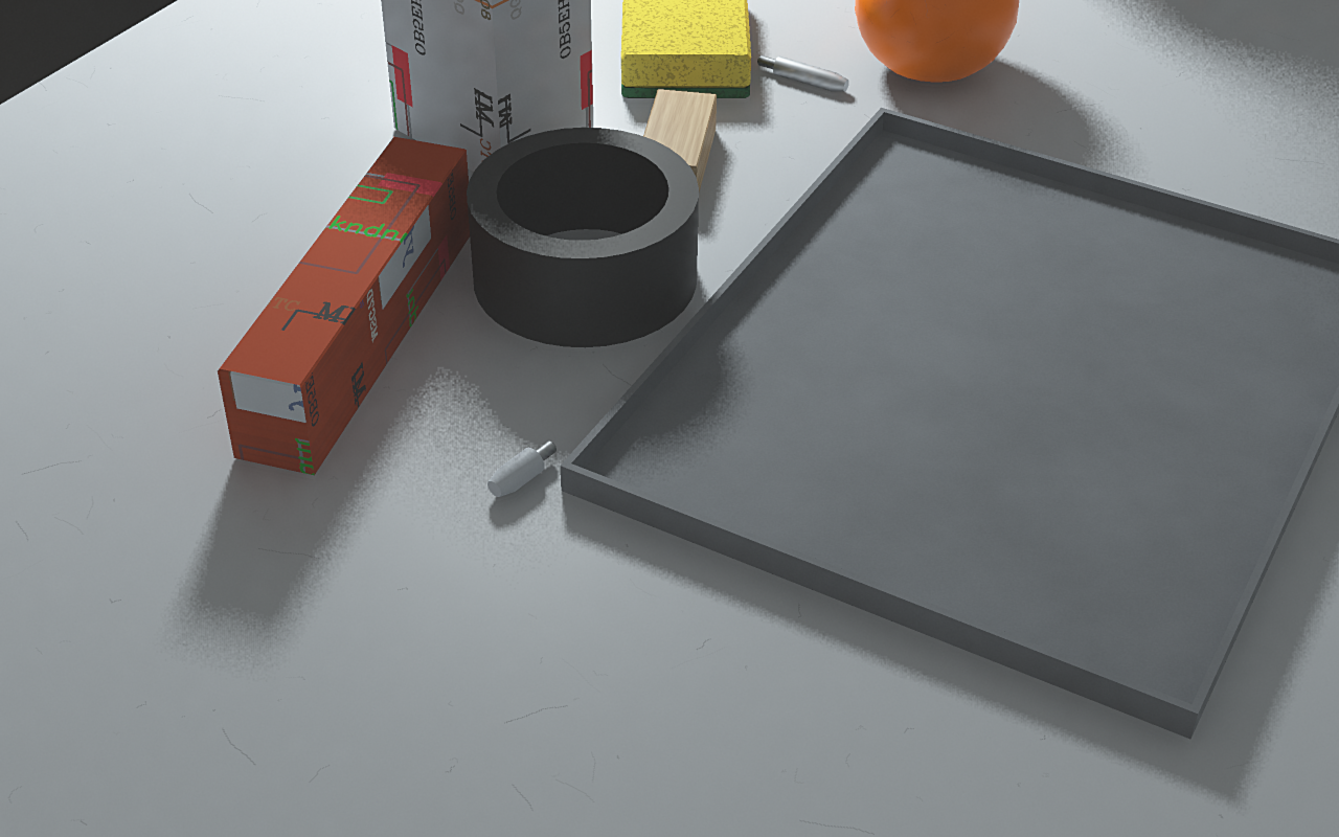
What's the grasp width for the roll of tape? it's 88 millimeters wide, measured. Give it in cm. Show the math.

Actual size ~ 8.8 cm (as stated)
There's nothing to calculate: the width is 8.8 cm.
